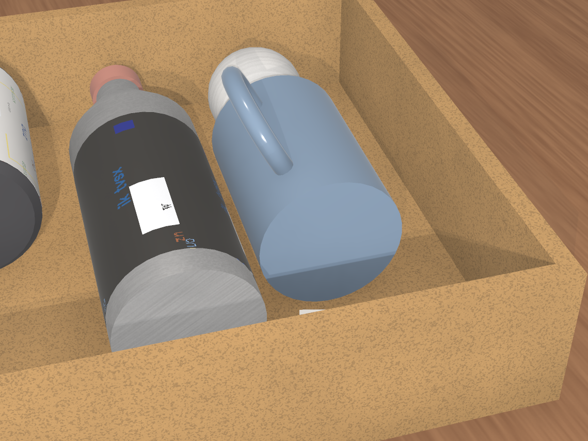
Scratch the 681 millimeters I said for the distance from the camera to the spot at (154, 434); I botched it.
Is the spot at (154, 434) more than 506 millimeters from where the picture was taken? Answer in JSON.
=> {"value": false}
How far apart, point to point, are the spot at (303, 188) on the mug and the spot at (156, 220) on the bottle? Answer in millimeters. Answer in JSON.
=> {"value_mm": 69}
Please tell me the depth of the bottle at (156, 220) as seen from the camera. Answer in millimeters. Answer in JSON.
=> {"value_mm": 464}
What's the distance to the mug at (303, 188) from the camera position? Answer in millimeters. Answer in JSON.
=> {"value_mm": 483}
